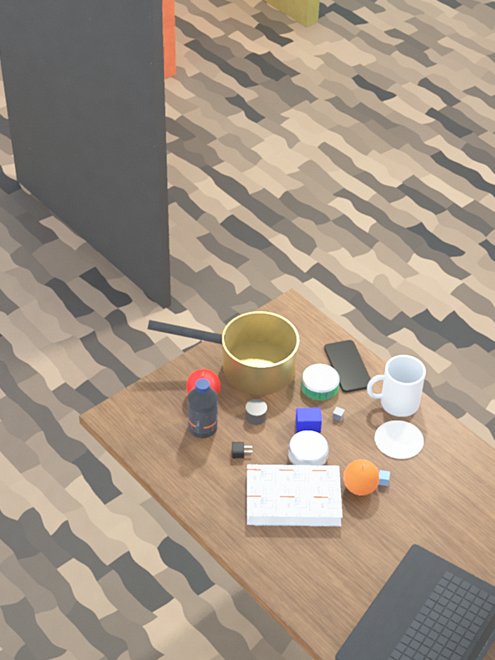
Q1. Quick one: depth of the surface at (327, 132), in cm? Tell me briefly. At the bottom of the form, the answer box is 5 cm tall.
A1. About 463 cm.

